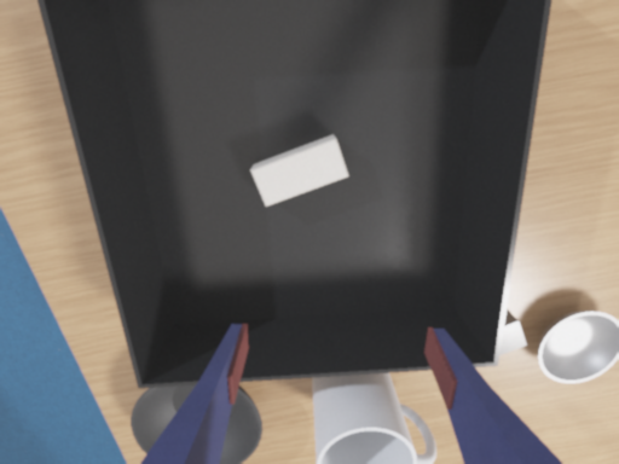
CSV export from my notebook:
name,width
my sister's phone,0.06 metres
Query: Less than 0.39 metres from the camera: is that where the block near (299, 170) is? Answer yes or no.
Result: yes
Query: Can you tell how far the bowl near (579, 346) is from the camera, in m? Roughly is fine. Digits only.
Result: 0.41
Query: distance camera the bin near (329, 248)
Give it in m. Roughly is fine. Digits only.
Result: 0.36
